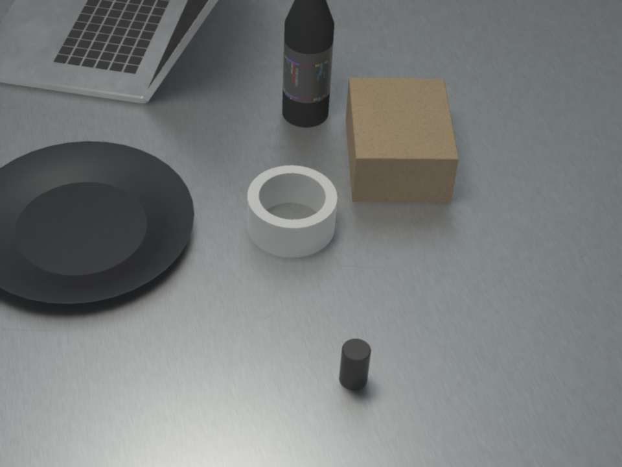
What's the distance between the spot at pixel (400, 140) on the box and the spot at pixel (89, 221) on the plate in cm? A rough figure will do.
Looks like 37 cm.
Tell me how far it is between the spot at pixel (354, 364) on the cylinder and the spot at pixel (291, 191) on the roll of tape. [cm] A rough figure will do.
Looks like 28 cm.
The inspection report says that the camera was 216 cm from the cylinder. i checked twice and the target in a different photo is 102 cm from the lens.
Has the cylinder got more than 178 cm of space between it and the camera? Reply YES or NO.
YES.
